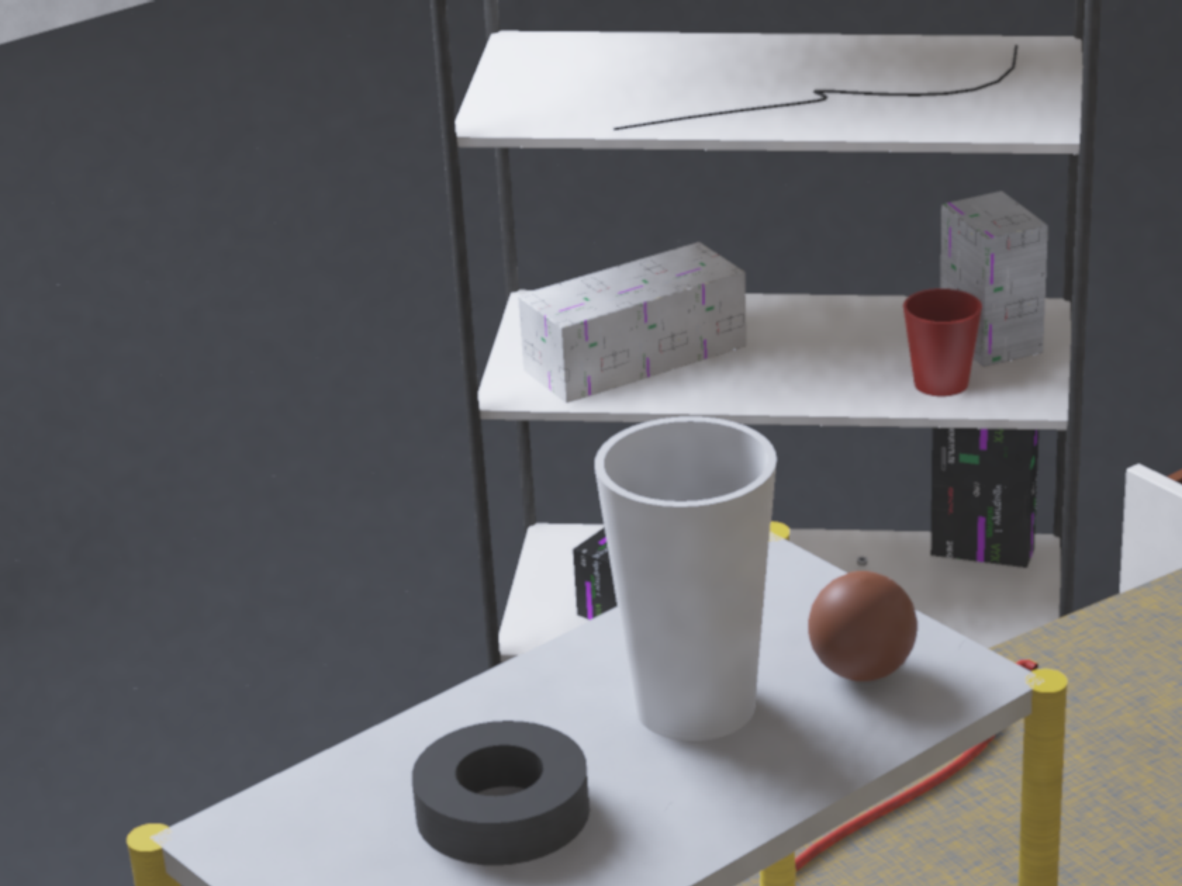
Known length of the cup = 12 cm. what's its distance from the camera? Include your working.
Physical size ≈ 12.0 cm (from the question)
Edges: (678, 418), (730, 733)
Apparent size = sqrt((730 - 678)^2 + (733 - 418)^2) = 319 px
Focal length ≈ 2850 px
Depth = focal length * physical size / apparent size = 2850 * 12.0 / 319 = 107.2 cm
